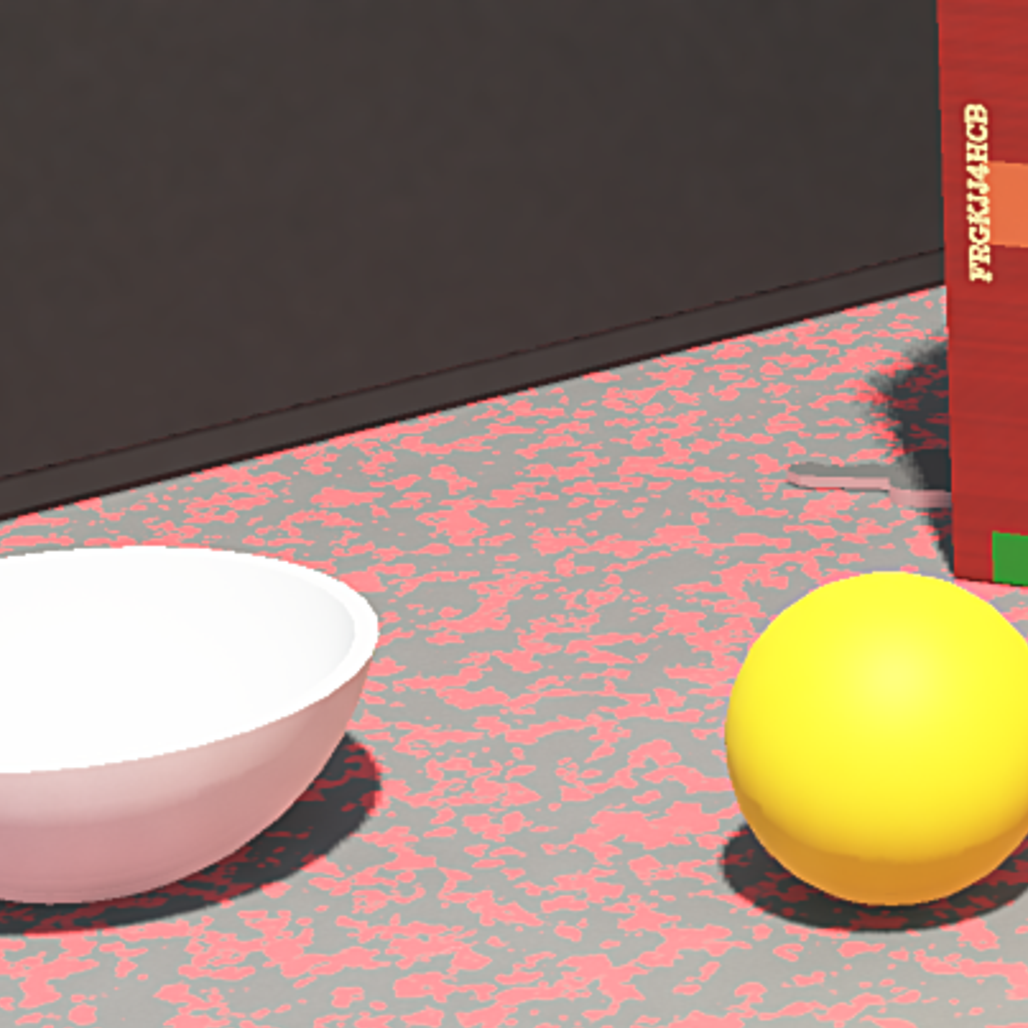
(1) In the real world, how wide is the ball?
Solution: About 4.2 cm.
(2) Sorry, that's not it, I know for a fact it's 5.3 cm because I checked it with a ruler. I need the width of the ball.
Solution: 5.3 cm.
